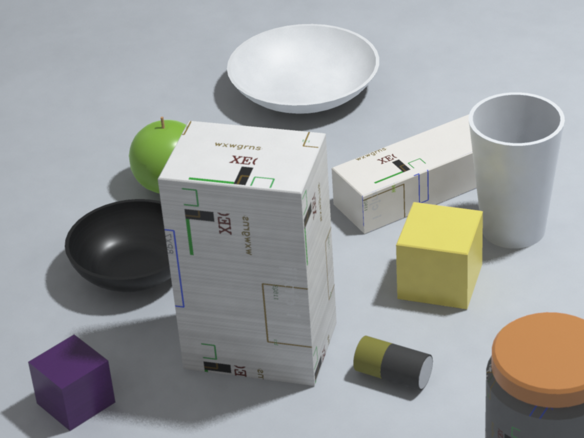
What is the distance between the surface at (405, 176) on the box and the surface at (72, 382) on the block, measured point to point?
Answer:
12.8 inches
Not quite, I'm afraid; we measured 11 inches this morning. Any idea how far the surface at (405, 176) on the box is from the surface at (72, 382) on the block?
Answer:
11 inches
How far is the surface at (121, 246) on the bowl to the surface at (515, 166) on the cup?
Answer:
10.6 inches
